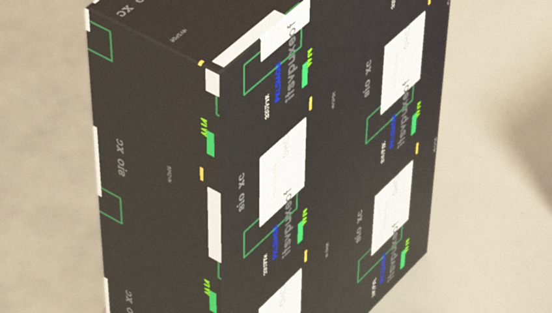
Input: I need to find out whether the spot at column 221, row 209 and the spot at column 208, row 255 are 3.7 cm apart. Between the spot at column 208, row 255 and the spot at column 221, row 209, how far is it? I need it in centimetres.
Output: 2.9 cm
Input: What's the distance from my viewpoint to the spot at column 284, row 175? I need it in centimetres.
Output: 76.3 cm
